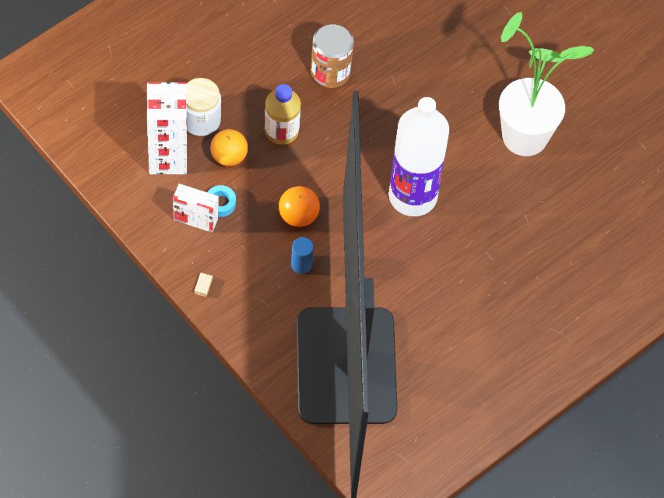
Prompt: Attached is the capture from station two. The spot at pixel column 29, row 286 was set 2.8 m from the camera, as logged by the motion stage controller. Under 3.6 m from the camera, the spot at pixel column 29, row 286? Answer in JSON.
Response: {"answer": true}

